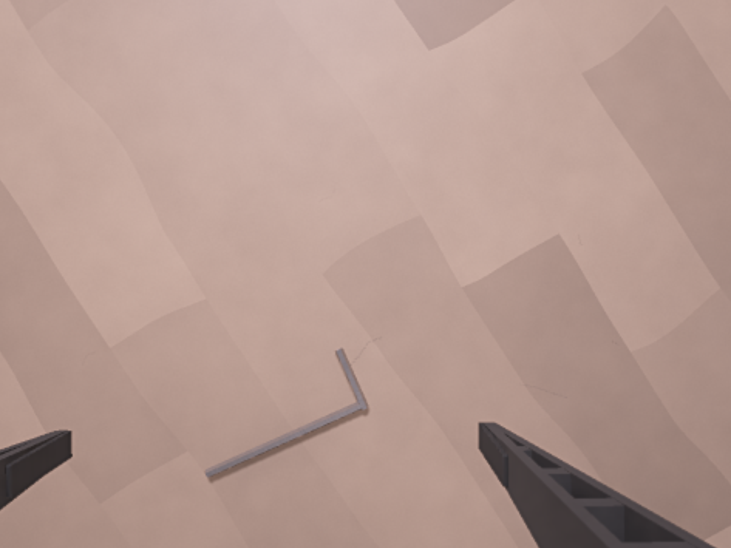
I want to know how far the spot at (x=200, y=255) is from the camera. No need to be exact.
Its depth is about 9 inches.

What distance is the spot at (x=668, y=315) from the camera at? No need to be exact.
Around 9 inches.

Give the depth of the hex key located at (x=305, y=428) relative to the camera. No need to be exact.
It's about 9 inches away.

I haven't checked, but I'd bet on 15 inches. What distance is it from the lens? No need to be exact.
The hex key located at (x=305, y=428) sits about 9 inches away.

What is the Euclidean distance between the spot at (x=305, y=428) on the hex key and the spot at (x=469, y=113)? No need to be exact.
It's about 7 inches.

